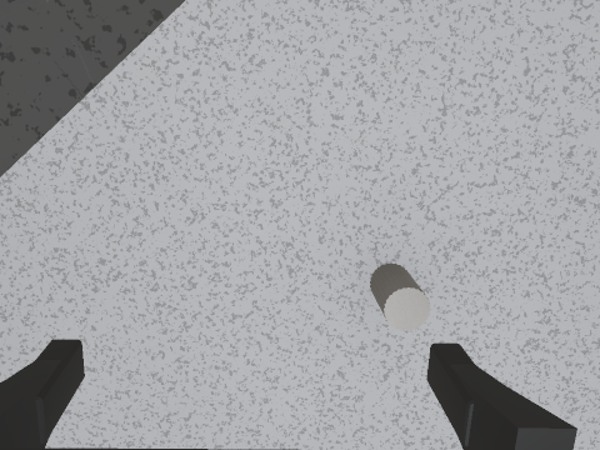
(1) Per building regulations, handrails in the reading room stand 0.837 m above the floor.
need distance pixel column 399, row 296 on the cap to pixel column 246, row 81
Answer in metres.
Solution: 0.096 m
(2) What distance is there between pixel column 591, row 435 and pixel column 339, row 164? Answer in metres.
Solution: 0.163 m
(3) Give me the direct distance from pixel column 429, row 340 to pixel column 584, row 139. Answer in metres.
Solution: 0.098 m
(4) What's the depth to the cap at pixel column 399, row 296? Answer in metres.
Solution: 0.185 m
